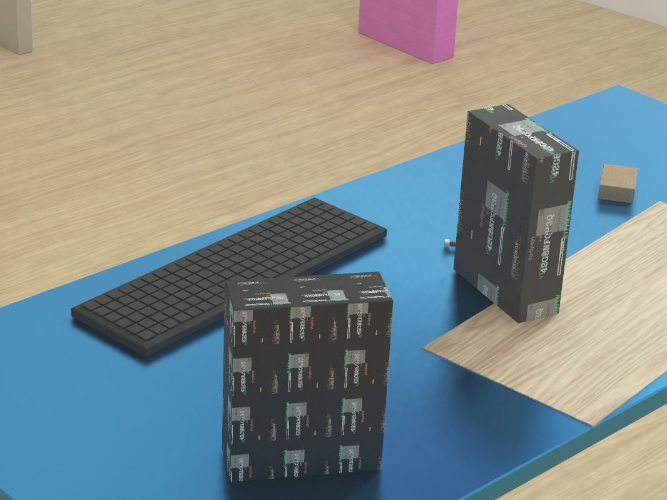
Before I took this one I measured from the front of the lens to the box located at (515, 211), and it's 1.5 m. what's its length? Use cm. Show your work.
Distance = 150.0 cm (as stated)
Opposite edges: (506, 313), (524, 114)
Span in the image = sqrt((524 - 506)^2 + (313 - 114)^2) = 200 px
Focal length: about 1680 px
Real span = distance * span in the image / focal length = 150.0 * 200 / 1680 = 17.9 cm
